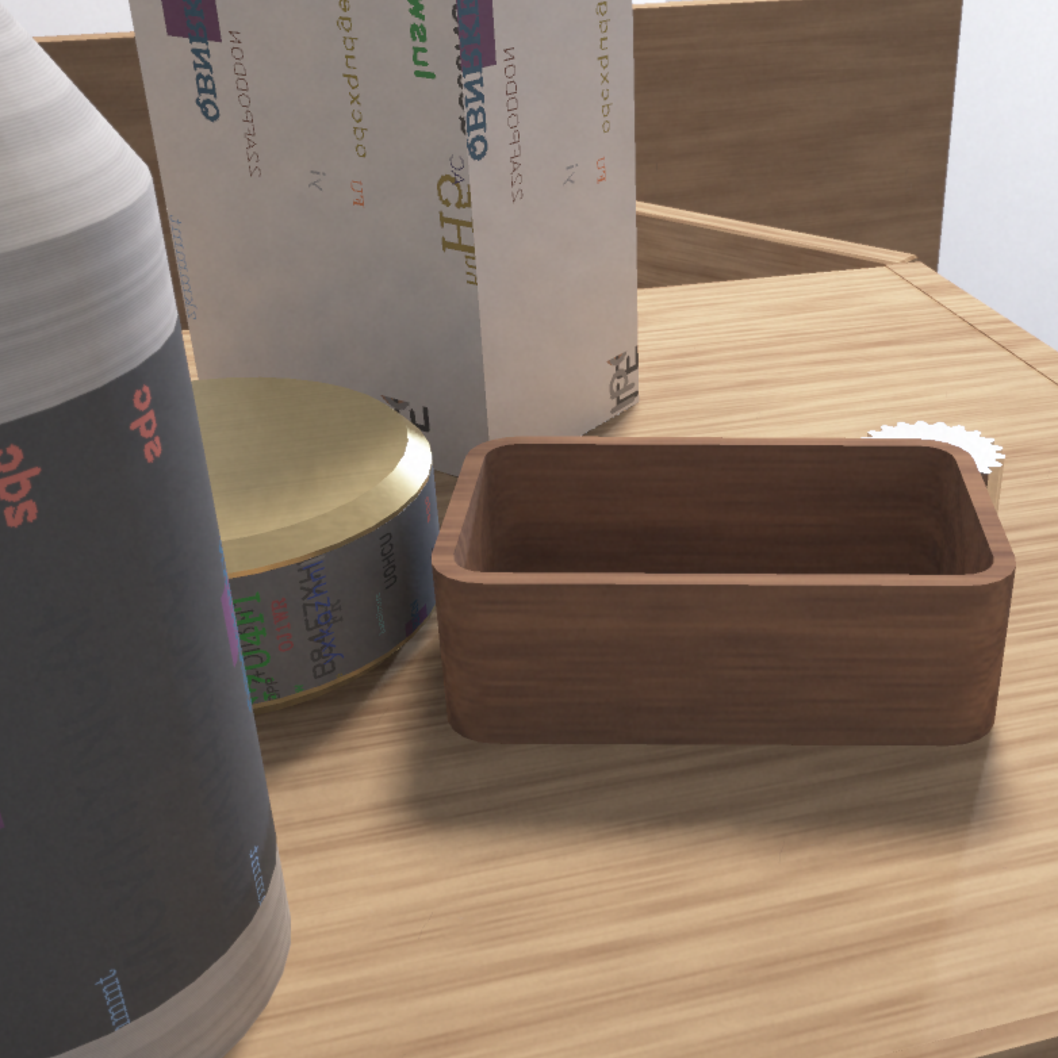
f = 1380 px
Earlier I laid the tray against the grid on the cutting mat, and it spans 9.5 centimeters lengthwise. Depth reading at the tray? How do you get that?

Physical size = 9.5 cm (as stated)
Opposite edges: (434, 589), (1011, 592)
Size in the image = sqrt((1011 - 434)**2 + (592 - 589)**2) = 577 px
Depth = focal length * physical size / size in the image = 1380 * 9.5 / 577 = 22.7 cm
